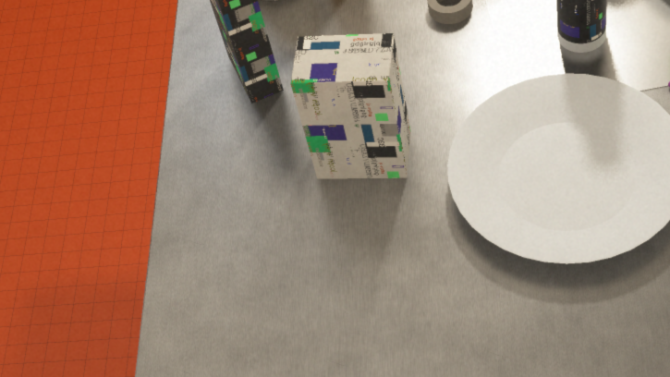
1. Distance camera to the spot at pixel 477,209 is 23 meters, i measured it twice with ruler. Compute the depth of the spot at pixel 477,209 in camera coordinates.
I think there's been a mix-up: it looks like 1.36 meters, not 23 meters.
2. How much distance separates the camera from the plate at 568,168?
1.39 meters
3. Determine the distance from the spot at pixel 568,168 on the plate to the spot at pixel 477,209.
0.11 meters
